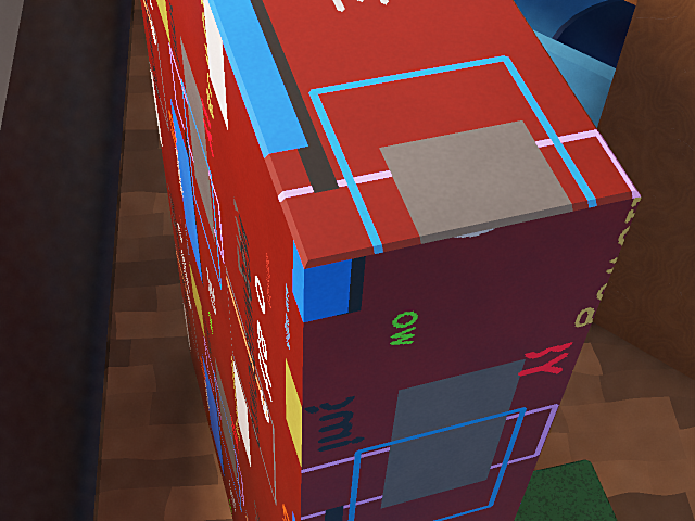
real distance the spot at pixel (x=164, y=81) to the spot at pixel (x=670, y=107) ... 7.9 inches.
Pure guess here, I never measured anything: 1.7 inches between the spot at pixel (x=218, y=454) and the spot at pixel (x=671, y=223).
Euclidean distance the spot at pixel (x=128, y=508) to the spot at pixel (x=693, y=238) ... 10.4 inches.
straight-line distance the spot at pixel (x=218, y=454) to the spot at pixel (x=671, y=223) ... 8.4 inches.
